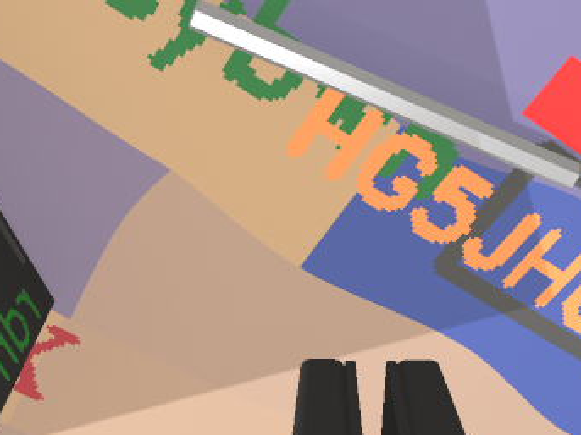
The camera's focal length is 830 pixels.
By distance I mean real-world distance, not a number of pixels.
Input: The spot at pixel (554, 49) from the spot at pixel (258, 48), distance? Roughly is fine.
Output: They're about 5 centimetres apart.
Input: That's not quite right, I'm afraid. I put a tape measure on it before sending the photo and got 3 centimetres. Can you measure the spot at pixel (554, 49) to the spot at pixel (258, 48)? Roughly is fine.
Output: No need to estimate: it's 3 centimetres.
